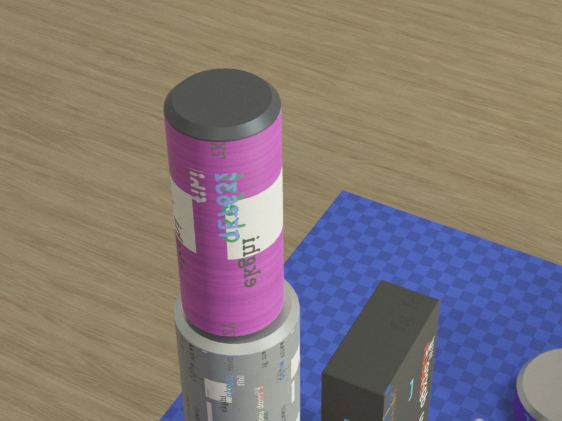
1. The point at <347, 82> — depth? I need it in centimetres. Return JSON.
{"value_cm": 265.5}
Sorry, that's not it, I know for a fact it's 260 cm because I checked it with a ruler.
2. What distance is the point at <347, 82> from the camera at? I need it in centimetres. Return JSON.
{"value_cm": 260}
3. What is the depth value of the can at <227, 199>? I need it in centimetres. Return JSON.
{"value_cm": 53.9}
